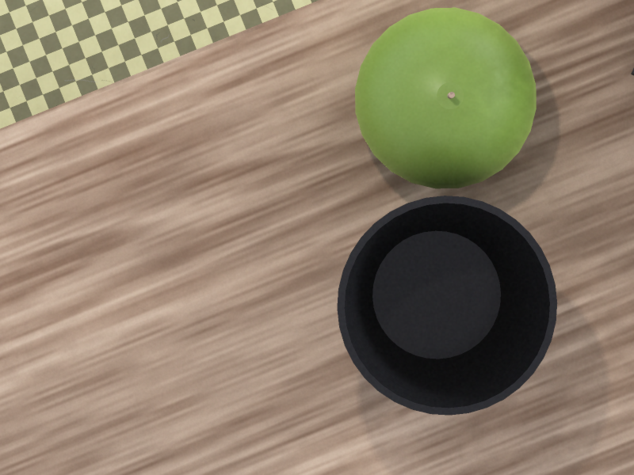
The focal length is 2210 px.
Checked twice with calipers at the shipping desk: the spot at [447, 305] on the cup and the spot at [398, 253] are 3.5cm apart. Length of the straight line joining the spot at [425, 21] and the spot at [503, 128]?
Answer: The distance from the spot at [425, 21] to the spot at [503, 128] is 6.2cm.
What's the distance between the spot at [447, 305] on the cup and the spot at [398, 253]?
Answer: The spot at [447, 305] on the cup and the spot at [398, 253] are 3.5cm apart.
